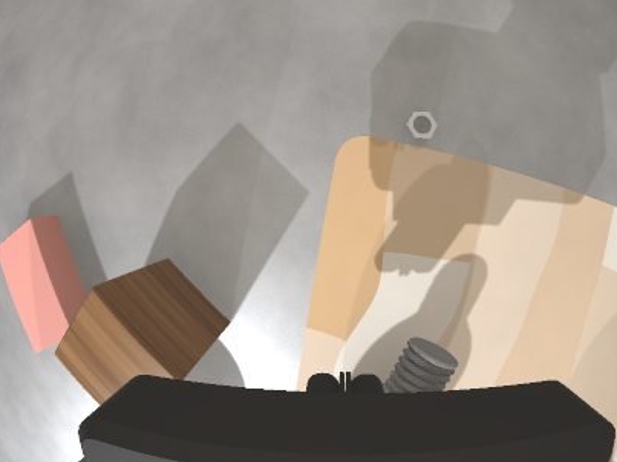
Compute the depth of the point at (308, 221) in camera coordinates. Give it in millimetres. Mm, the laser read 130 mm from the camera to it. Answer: 130
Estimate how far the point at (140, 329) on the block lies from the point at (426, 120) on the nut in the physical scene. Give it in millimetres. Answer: 119
